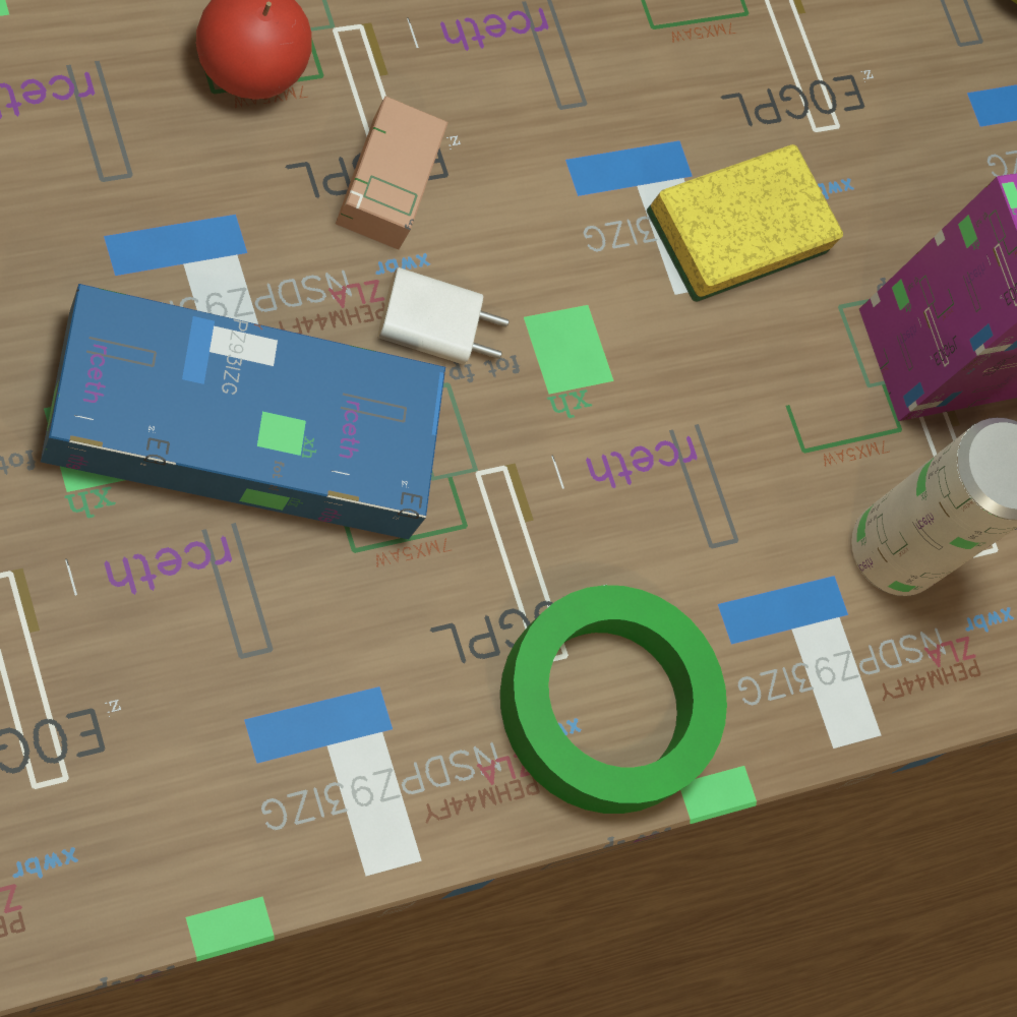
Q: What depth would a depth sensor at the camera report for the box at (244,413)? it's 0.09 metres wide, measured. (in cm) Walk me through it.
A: Actual size ~ 9.0 cm (as stated)
Endpoints: (229, 500), (266, 326)
Size in pixels = sqrt((266 - 229)**2 + (500 - 326)**2) = 178 px
Focal length ~ 2500 px
Distance from the camera = focal length * actual size / size in pixels = 2500 * 9.0 / 178 = 126.4 cm
